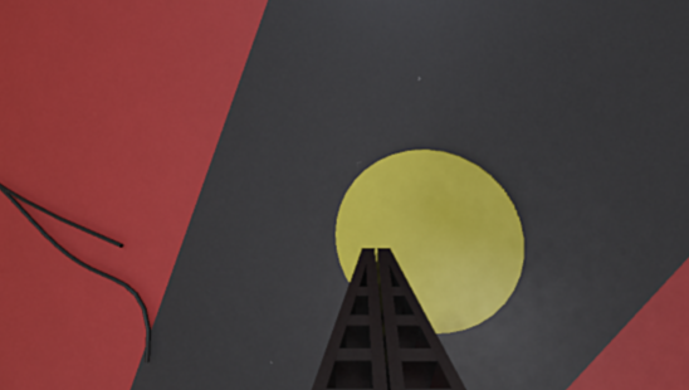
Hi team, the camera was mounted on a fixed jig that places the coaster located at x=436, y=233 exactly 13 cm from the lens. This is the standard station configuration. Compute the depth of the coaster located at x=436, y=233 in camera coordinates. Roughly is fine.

13 cm

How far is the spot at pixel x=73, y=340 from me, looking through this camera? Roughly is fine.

24 cm

